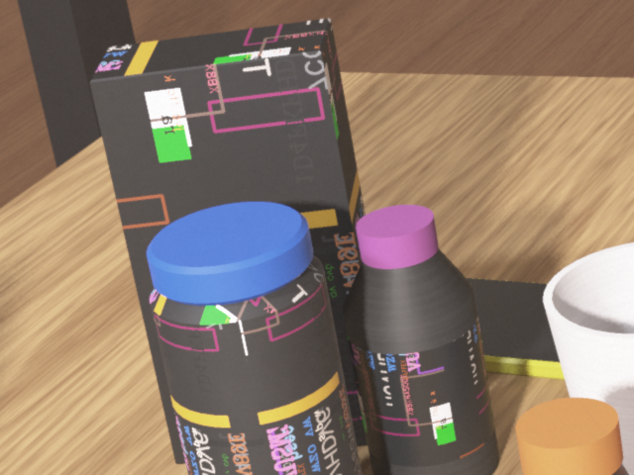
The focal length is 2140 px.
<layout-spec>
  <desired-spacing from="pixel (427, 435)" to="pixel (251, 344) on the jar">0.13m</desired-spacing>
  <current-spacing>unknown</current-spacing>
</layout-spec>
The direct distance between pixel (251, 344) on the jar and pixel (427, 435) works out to 0.109m.
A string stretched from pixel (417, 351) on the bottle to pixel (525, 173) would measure 0.326m.
